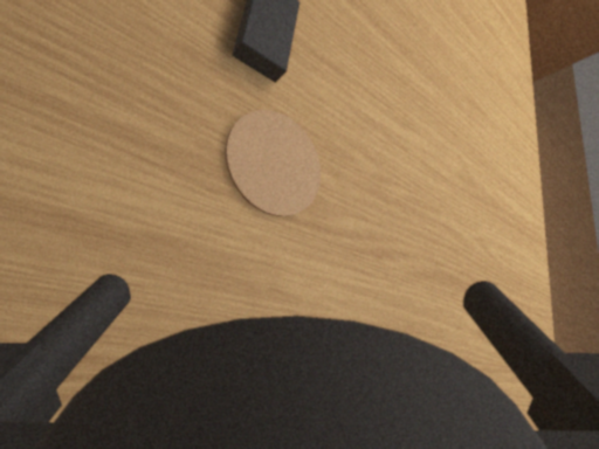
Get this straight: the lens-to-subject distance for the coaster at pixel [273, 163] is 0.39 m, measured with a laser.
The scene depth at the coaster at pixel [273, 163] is 0.39 m.
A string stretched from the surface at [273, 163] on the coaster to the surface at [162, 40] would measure 0.174 m.
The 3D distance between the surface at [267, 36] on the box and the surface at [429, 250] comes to 0.426 m.
